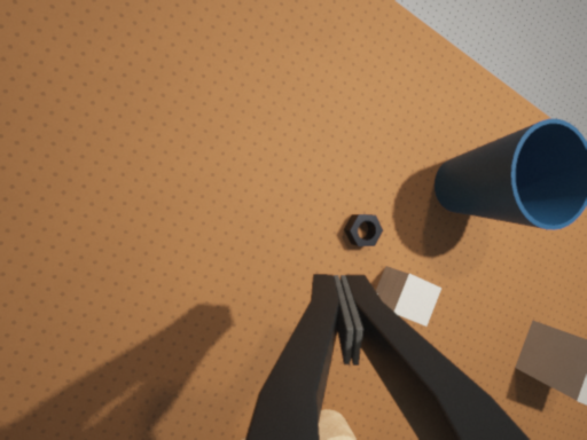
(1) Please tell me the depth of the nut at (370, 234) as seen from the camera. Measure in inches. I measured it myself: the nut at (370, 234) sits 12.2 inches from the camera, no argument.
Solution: 12.2 inches
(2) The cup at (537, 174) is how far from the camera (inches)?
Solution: Roughly 11.5 inches
